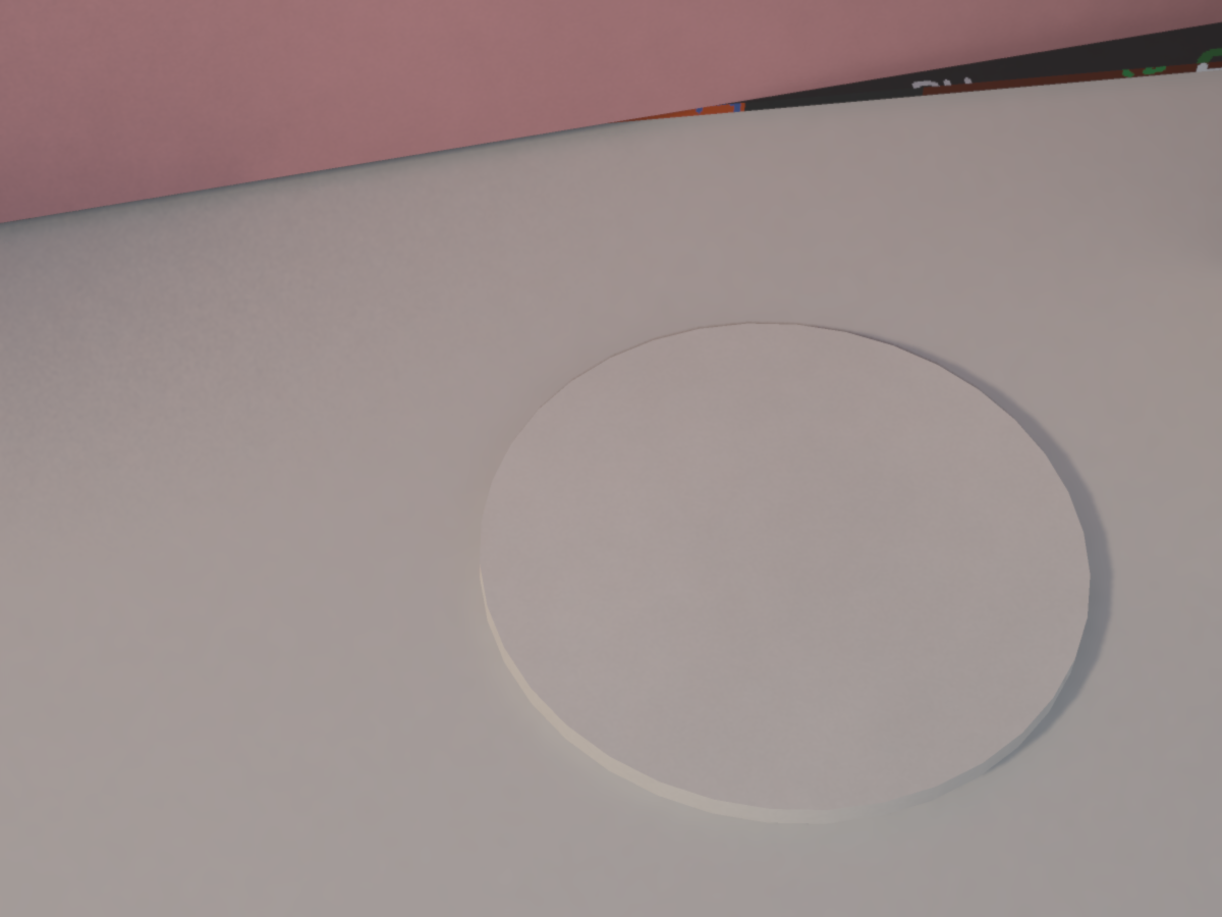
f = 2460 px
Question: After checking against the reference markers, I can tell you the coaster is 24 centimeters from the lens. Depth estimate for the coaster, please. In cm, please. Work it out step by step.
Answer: Distance ~ 24.0 cm (as stated)
There's nothing to calculate: the depth is 24.0 cm.
